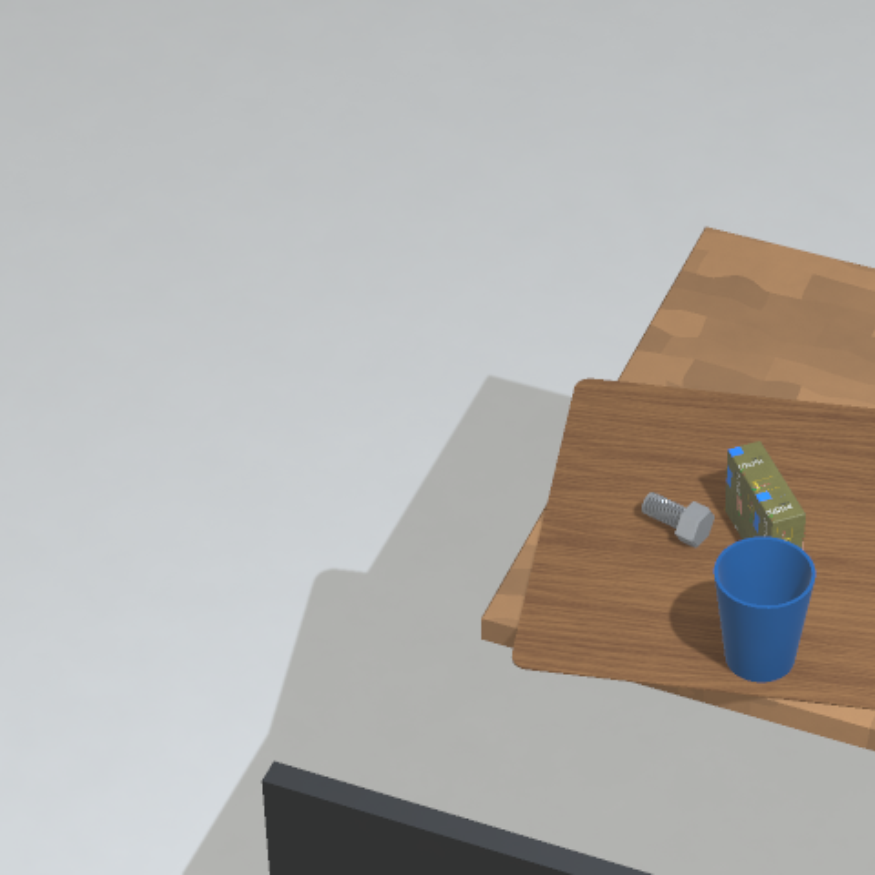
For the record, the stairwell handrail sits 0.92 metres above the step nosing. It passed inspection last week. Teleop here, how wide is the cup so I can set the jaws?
around 0.07 metres
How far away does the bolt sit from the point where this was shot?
around 2.92 metres
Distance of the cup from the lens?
around 2.75 metres
